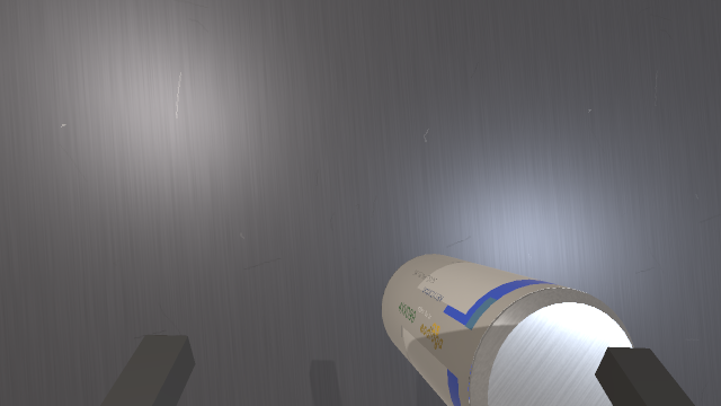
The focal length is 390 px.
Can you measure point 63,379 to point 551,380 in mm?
Somewhere around 237 mm.
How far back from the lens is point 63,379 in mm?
Somewhere near 206 mm.
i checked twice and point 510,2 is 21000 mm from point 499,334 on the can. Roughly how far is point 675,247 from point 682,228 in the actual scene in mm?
Roughly 16 mm in a straight line.
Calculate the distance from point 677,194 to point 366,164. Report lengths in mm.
Roughly 239 mm in a straight line.
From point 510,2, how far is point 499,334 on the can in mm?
About 235 mm, going by the photo. Is 21000 mm a typo?
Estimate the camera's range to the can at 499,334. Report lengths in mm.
I'd say 126 mm.
